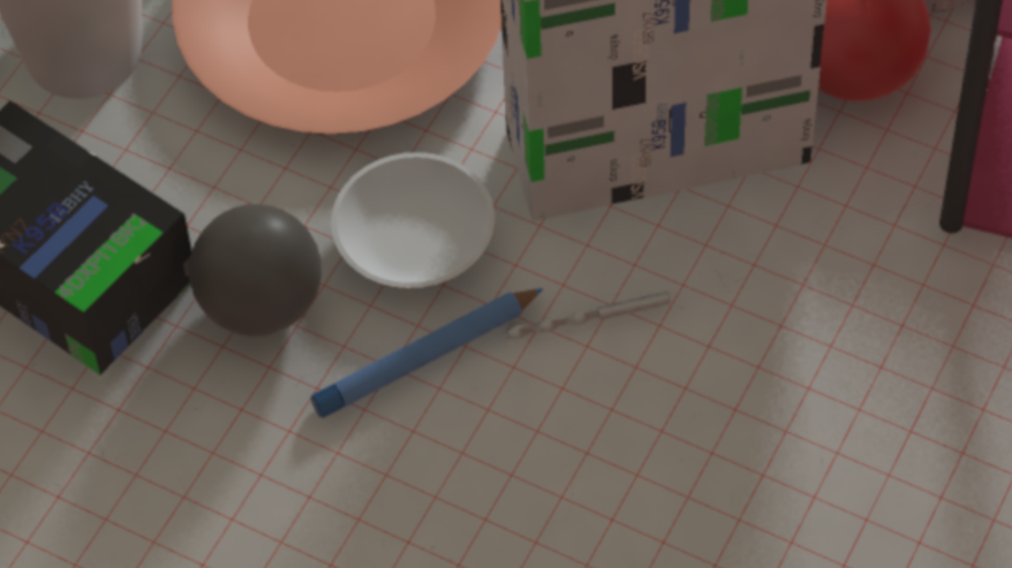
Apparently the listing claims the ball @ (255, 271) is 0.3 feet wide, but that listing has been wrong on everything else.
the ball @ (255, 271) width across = 0.2 feet
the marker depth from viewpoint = 4.7 feet
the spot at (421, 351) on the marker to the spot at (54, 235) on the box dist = 0.6 feet
